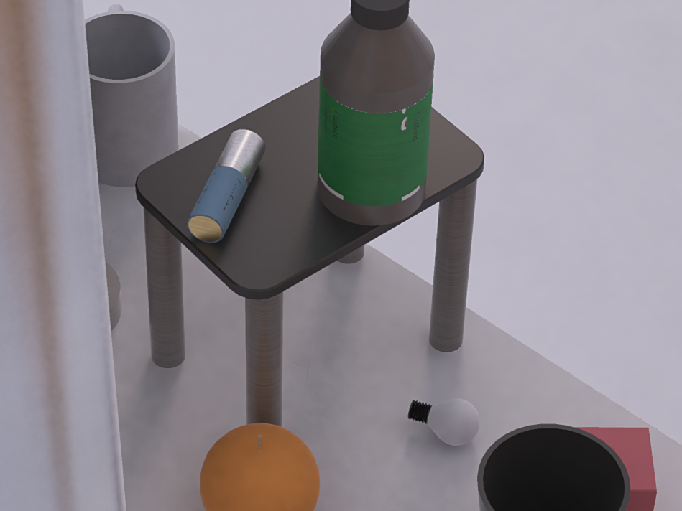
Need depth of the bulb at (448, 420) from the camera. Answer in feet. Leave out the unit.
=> 4.5
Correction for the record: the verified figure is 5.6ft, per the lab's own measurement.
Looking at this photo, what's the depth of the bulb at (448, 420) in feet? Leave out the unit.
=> 5.6
